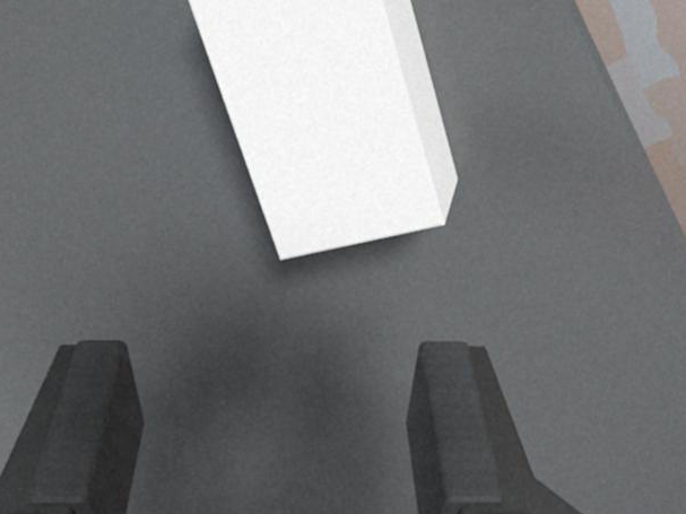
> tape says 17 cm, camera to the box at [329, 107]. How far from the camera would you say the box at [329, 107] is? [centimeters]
17
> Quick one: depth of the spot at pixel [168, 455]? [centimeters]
28
